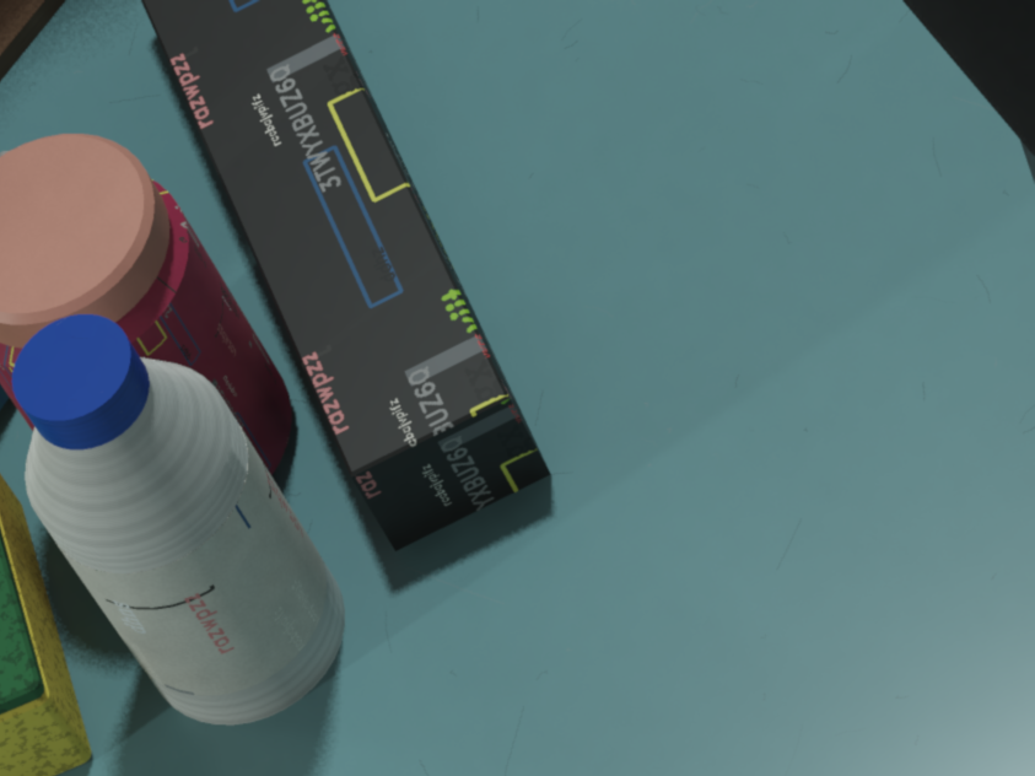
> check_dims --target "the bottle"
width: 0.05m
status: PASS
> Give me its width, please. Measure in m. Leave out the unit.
0.05
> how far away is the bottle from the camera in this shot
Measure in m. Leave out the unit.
1.24
